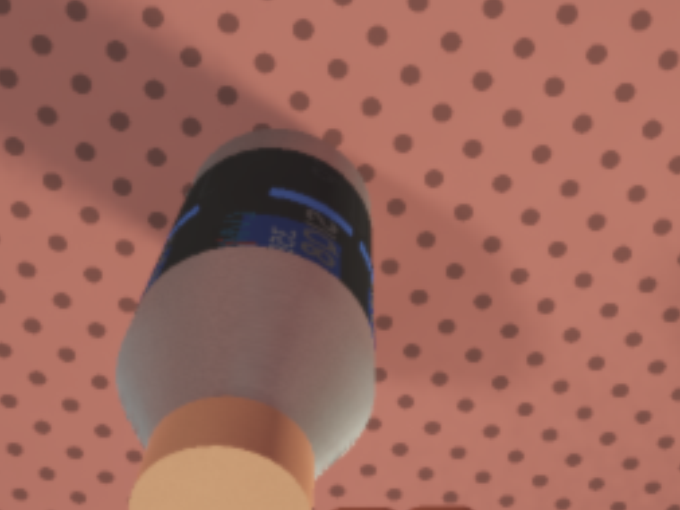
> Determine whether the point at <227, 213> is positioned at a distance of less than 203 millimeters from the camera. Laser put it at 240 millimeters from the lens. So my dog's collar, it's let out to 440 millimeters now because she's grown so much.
no
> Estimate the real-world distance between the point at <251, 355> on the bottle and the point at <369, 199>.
approximately 122 millimeters
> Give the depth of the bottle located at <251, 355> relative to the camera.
approximately 197 millimeters
